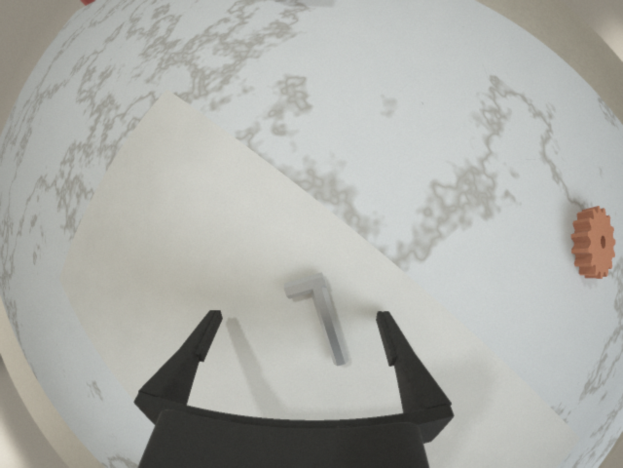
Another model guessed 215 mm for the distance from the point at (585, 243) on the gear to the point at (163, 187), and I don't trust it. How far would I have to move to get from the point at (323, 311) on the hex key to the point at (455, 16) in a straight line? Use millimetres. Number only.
271
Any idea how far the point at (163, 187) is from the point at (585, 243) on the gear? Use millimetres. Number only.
301
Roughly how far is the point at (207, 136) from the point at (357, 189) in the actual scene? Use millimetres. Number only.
102
